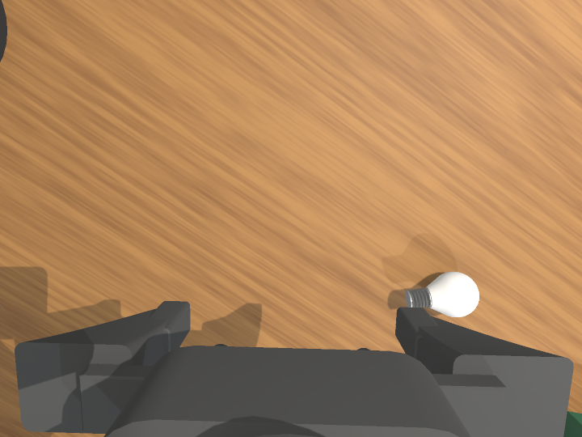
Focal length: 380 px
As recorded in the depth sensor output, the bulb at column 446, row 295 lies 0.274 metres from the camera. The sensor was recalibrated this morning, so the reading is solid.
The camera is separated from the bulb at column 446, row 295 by 0.274 metres.
